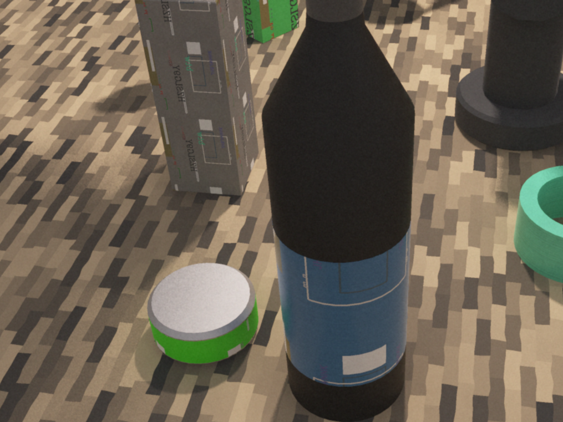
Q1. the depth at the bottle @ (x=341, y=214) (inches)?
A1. 18 inches.

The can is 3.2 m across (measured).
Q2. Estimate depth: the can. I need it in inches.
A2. 24.4 inches.

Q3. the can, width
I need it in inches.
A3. It looks closer to 3.2 inches, so I'd double-check that 3.2 m.

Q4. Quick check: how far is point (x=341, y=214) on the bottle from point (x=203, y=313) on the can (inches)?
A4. 8.1 inches.

